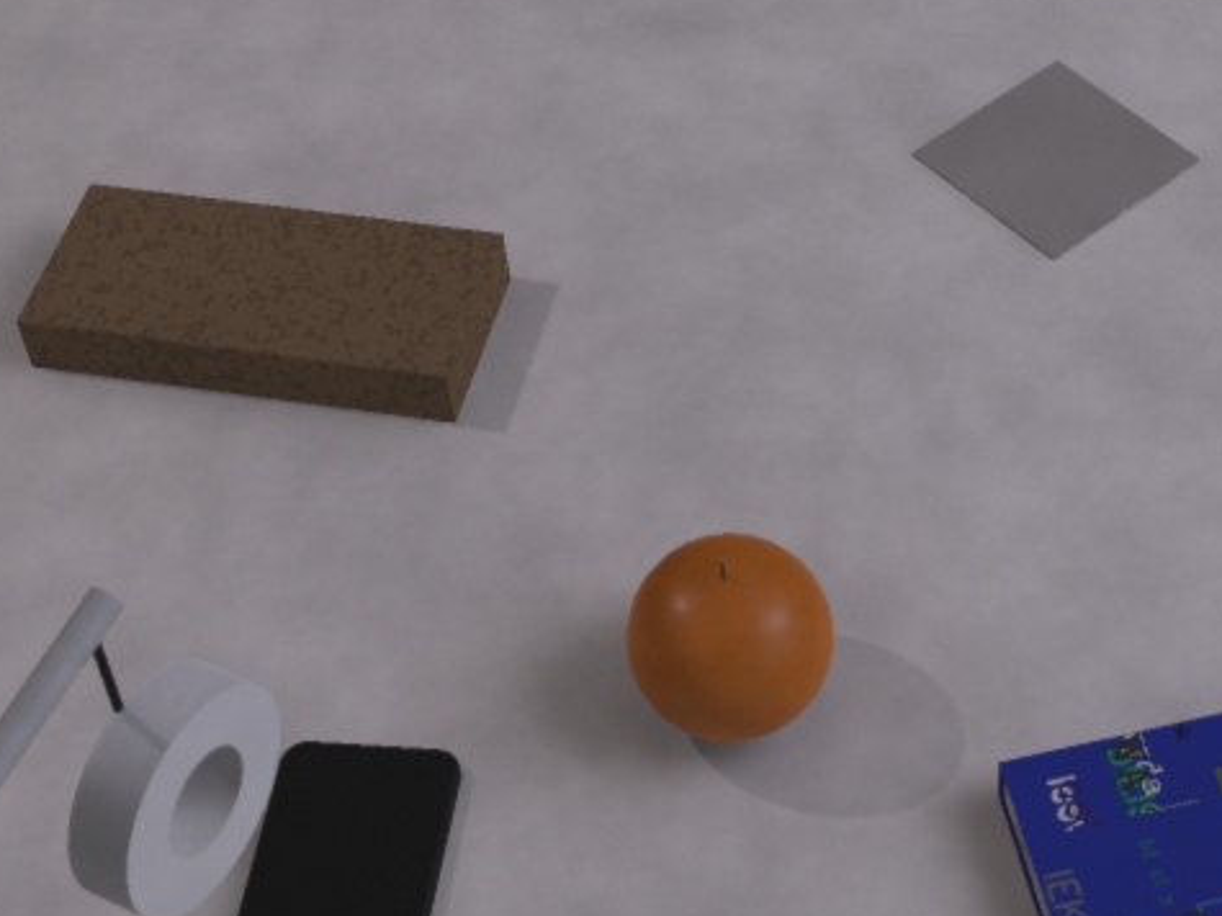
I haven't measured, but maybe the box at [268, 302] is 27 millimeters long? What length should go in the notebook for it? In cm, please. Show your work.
Distance from the camera: about 133.2 cm
Edges: (42, 273), (489, 329)
Apparent span = sqrt((489 - 42)^2 + (329 - 273)^2) = 450 px
Focal length: about 2940 px
Actual span = distance from the camera * apparent span / focal length = 133.2 * 450 / 2940 = 20.4 cm
